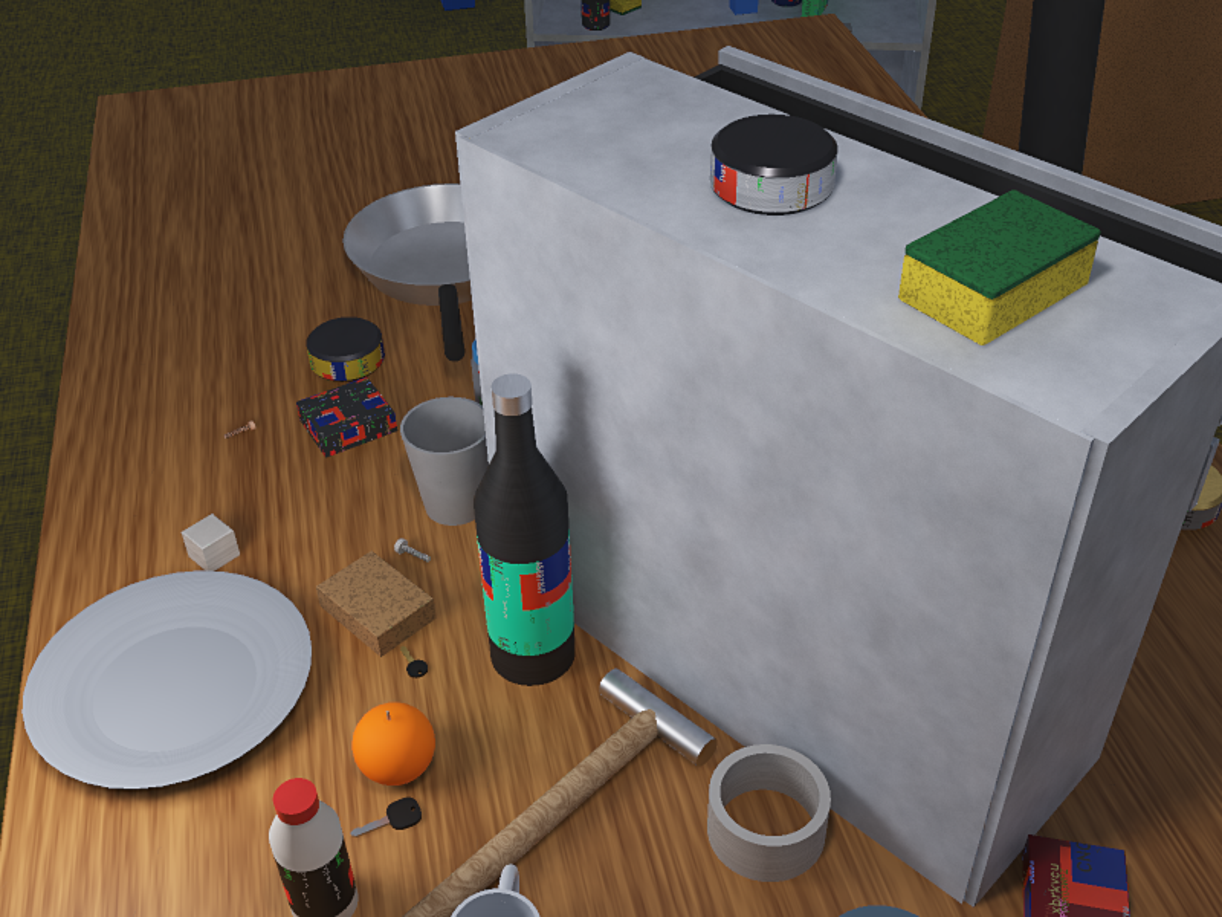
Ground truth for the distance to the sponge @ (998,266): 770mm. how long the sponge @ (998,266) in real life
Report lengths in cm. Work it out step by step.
Distance ≈ 77.0 cm, as given
Edges: (919, 310), (1075, 218)
Apparent span = √((1075 − 919)² + (310 − 218)²) = 181 px
Focal length ≈ 1350 px
Real span = distance × apparent span / focal length = 77.0 × 181 / 1350 = 10.3 cm
